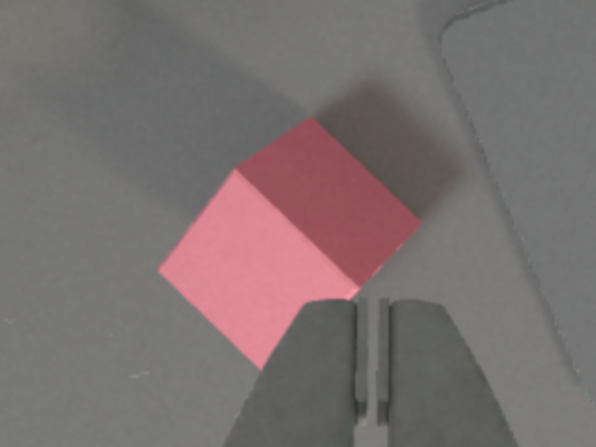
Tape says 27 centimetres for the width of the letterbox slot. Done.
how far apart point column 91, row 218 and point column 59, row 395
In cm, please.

10.2 centimetres.

